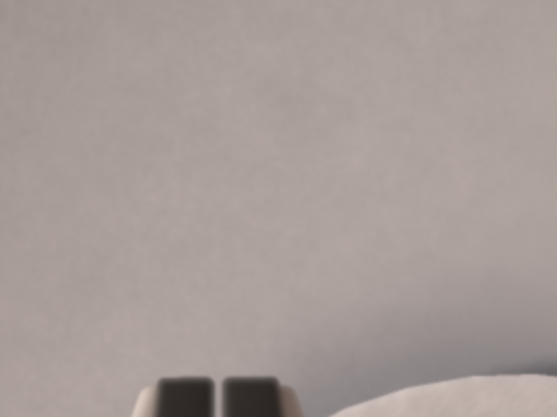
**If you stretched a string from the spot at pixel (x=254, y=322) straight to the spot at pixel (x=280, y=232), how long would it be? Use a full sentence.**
Measured point to point, the spot at pixel (x=254, y=322) and the spot at pixel (x=280, y=232) are 2.5 cm apart.

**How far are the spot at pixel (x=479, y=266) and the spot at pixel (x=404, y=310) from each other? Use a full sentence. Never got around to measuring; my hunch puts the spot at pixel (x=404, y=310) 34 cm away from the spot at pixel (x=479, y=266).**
The 3D distance between the spot at pixel (x=479, y=266) and the spot at pixel (x=404, y=310) comes to 2.1 cm.

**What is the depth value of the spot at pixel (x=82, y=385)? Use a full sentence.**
The range from the camera to the spot at pixel (x=82, y=385) is 17.3 cm.

